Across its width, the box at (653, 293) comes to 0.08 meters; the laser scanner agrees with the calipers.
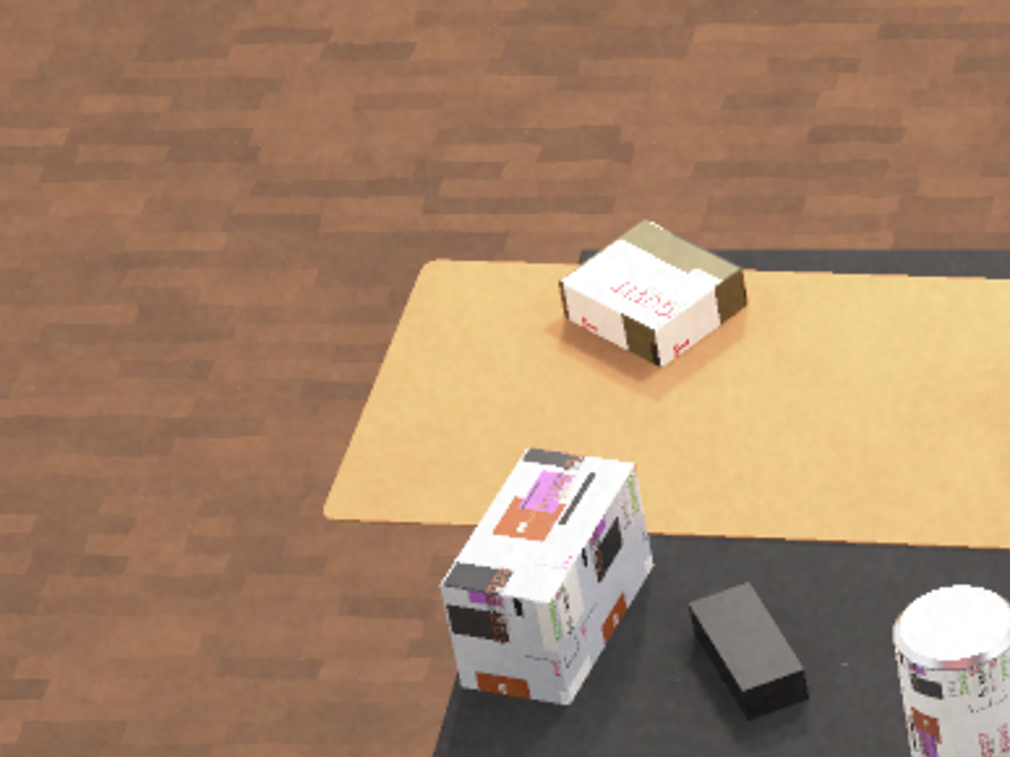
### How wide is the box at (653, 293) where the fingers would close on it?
0.08 meters

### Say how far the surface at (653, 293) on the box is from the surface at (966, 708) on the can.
0.45 meters

